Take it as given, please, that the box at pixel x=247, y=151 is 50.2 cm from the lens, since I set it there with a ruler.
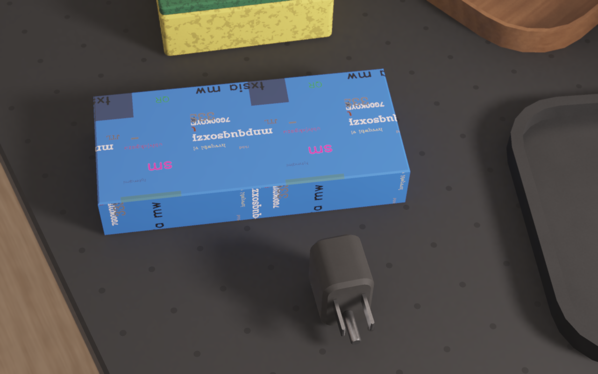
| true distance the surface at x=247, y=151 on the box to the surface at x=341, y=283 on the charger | 8.9 cm |
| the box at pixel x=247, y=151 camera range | 50.2 cm |
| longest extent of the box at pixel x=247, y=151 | 14.5 cm |
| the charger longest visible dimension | 4.7 cm |
